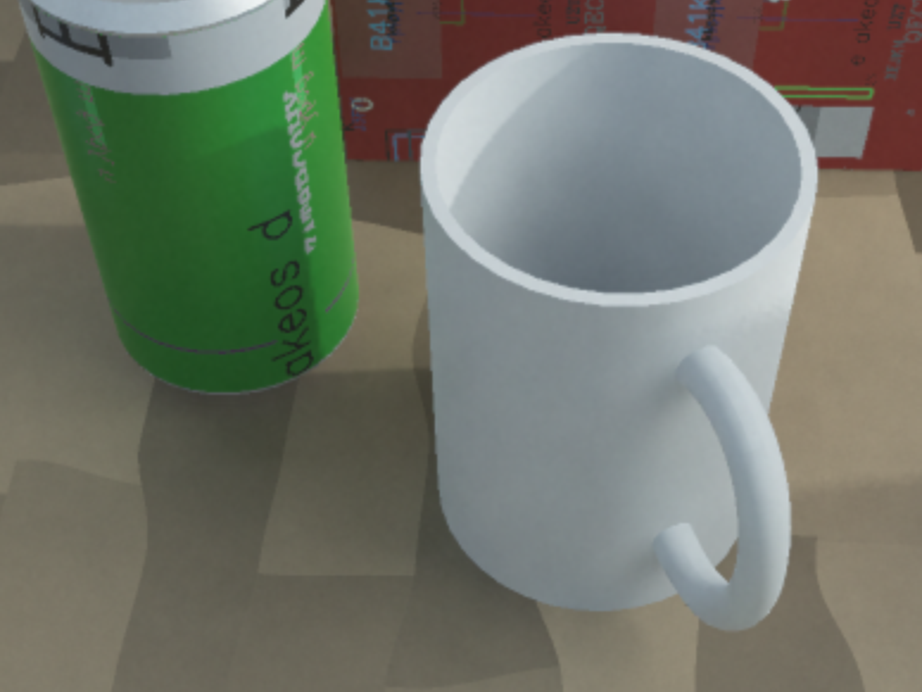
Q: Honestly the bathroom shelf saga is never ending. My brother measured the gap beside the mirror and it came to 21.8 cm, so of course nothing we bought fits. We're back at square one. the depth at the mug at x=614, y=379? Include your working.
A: True span ~ 7.2 cm
Edges: (428, 314), (781, 340)
Span in pixels = sqrt((781 - 428)**2 + (340 - 314)**2) = 354 px
Focal length ~ 1560 px
Depth = focal length * true span / span in pixels = 1560 * 7.2 / 354 = 31.7 cm
